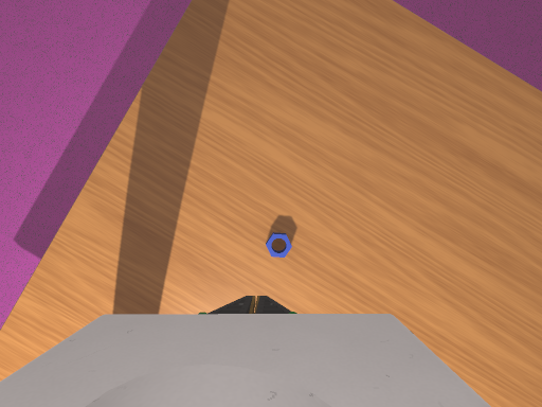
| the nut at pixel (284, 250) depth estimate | 389 millimetres |
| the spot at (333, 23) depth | 396 millimetres |
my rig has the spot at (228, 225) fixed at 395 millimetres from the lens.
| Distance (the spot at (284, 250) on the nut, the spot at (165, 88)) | 282 millimetres |
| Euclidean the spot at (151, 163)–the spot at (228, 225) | 139 millimetres |
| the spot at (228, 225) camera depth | 395 millimetres |
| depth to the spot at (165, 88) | 391 millimetres |
